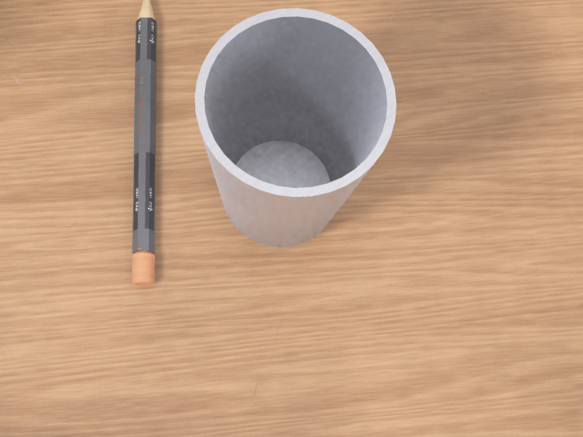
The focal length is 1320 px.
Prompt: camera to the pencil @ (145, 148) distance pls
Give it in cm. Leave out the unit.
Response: 51.3

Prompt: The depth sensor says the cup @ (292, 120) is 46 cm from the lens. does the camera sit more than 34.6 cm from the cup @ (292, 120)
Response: yep

